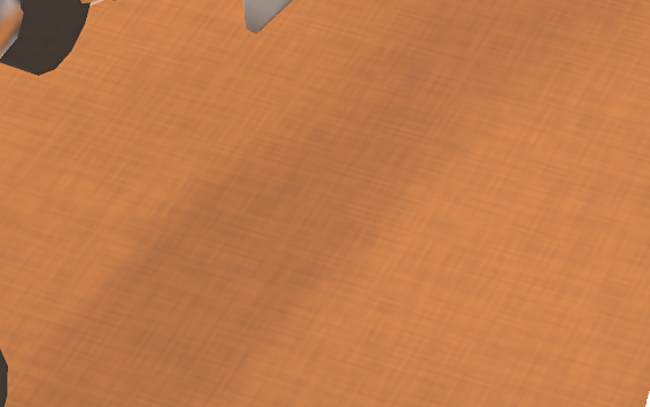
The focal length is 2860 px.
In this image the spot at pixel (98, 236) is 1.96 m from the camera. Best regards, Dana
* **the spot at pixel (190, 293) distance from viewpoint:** 1.92 m
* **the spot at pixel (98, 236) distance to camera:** 1.96 m
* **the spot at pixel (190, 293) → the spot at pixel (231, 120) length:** 0.18 m
